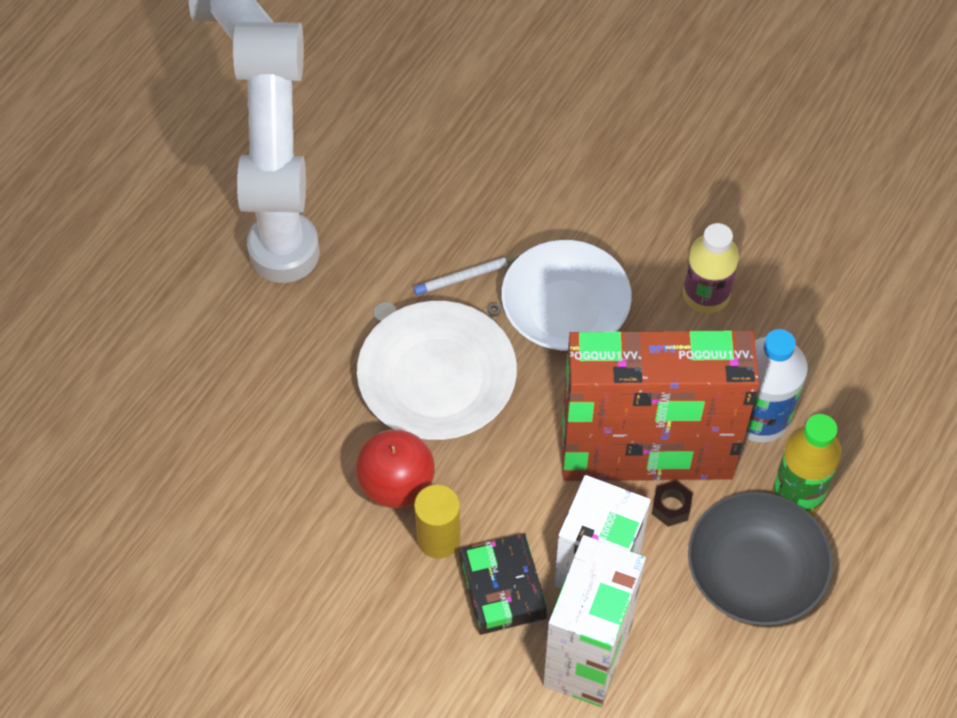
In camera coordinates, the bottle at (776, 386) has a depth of 1.78m.
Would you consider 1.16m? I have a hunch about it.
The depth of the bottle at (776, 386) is 1.78m.
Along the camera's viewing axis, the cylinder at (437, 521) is 1.74m out.
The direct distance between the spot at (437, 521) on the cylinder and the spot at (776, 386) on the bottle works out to 0.37m.
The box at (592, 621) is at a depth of 1.59m.
